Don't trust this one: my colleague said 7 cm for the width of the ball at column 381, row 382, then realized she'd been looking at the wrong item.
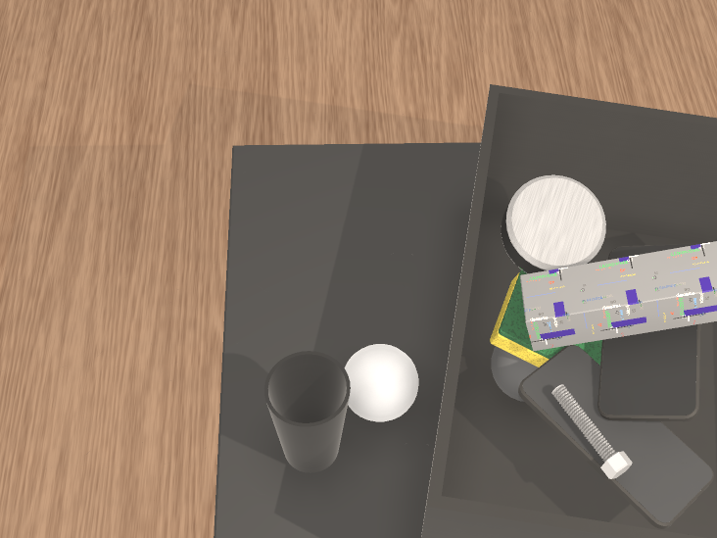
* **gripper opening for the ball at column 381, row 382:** 6 cm
